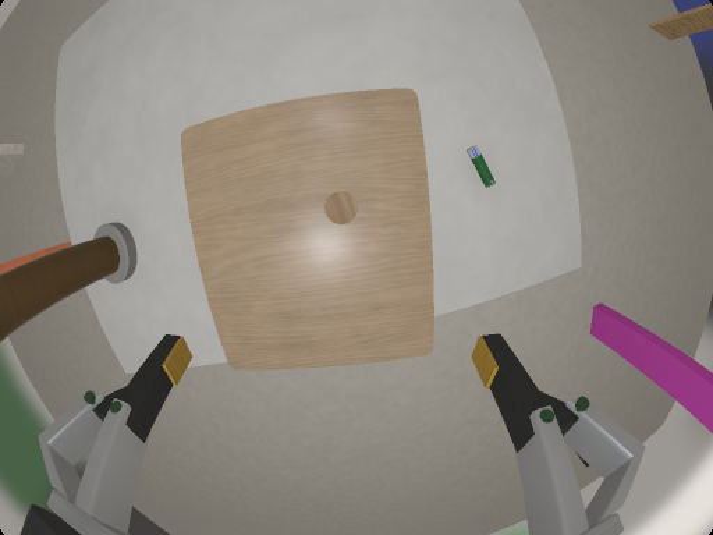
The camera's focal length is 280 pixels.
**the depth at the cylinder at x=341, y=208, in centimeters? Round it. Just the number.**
27

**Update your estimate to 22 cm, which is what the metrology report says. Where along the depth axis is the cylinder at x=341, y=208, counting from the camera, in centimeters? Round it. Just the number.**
22

